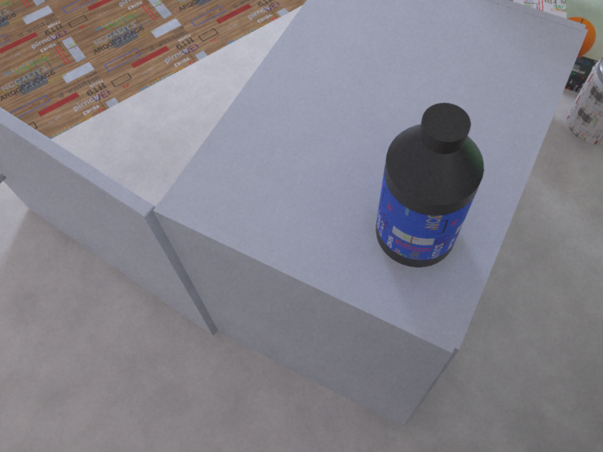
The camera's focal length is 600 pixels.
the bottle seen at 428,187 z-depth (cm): 38.7
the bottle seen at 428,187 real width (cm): 6.3
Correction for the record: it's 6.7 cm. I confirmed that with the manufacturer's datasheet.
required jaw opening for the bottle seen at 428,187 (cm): 6.7
